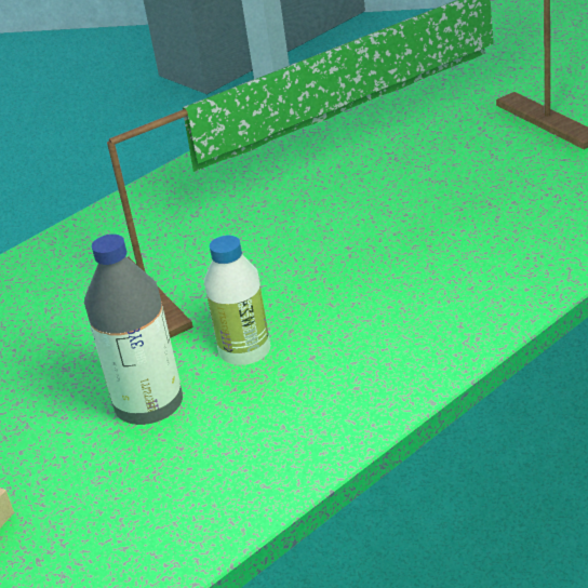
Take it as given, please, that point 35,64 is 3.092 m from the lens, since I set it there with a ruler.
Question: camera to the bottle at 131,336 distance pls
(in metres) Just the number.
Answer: 0.964

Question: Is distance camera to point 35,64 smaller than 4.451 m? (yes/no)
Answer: Yes.

